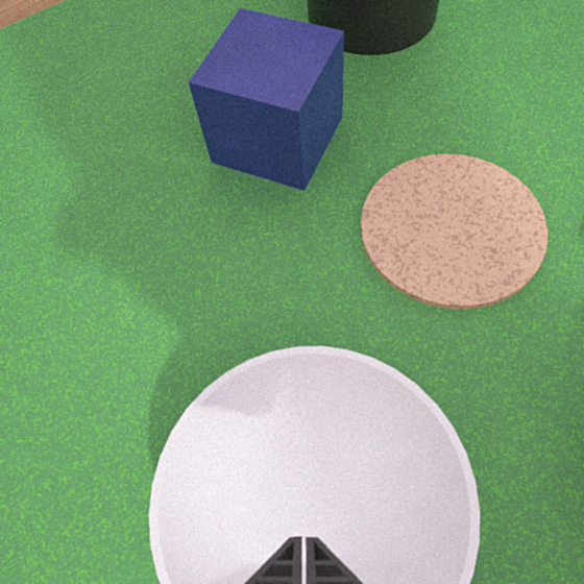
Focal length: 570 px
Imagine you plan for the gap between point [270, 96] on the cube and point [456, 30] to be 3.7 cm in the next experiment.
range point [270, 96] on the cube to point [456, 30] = 16.2 cm
